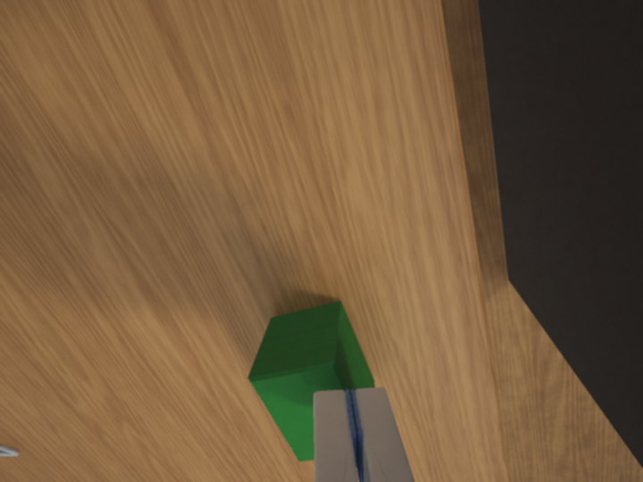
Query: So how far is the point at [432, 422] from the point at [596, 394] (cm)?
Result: 64.9
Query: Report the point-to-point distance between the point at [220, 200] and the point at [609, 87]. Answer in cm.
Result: 49.2
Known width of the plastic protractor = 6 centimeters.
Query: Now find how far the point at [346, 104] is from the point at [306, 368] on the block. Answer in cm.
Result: 10
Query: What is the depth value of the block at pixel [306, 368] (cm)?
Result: 12.8
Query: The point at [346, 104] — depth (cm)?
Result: 12.3
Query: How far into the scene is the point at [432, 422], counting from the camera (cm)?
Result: 19.1
